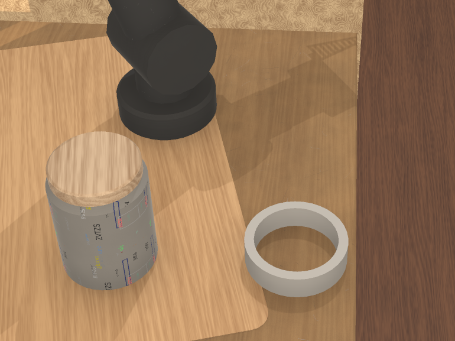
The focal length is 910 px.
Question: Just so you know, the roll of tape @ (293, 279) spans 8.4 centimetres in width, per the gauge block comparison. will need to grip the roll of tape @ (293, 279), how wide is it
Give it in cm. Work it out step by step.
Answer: True span = 8.4 cm, as given
So the width is 8.4 cm.
